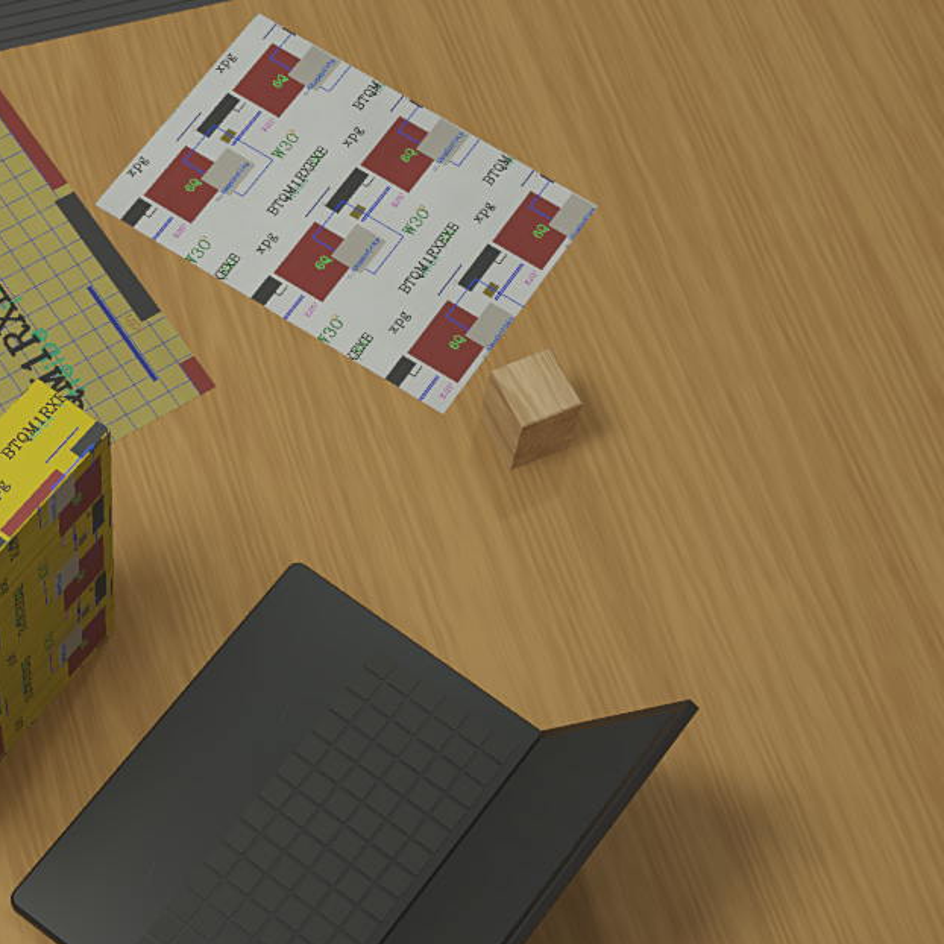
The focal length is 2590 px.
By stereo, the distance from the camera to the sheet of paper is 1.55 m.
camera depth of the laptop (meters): 1.37
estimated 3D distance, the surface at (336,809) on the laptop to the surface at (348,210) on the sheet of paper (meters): 0.38
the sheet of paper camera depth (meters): 1.55
